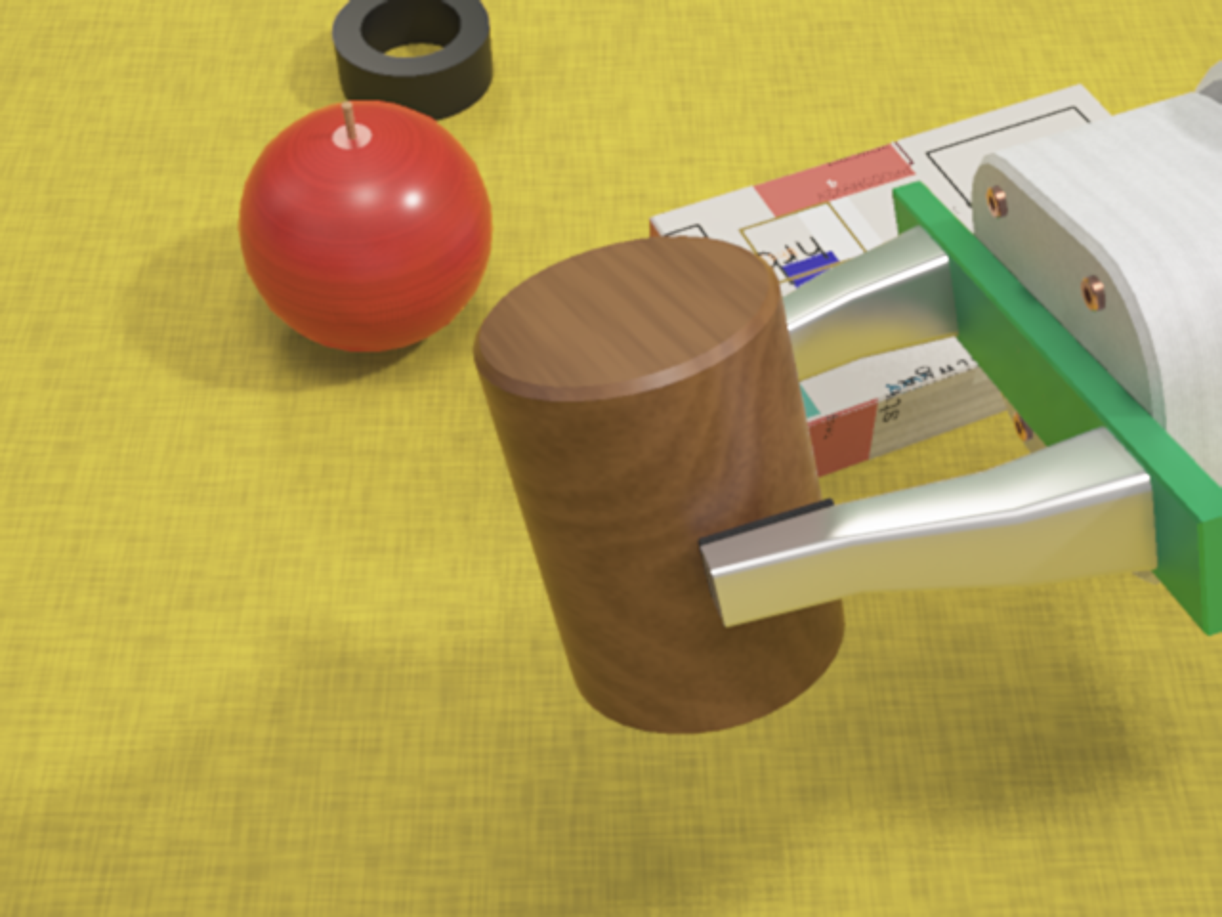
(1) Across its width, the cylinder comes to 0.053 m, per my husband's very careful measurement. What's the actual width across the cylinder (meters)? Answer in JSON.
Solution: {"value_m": 0.053}
